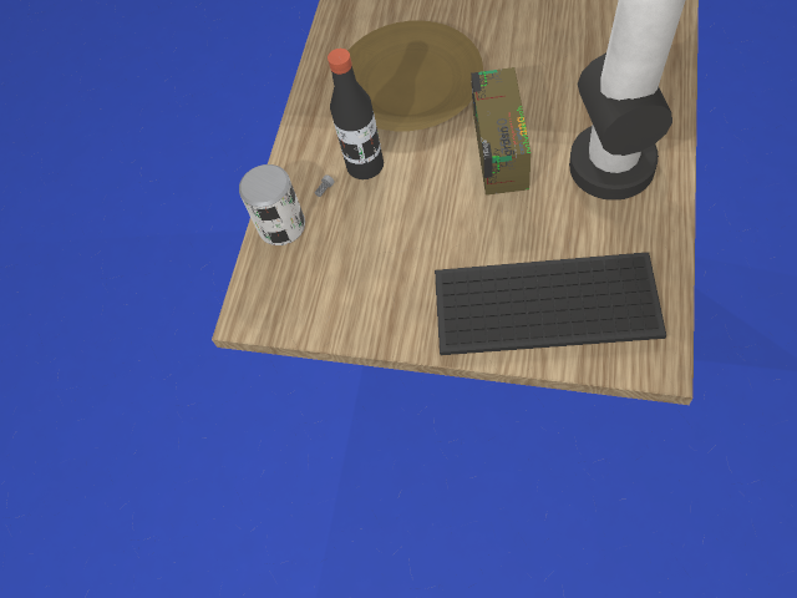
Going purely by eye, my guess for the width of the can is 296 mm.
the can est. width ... 71 mm.
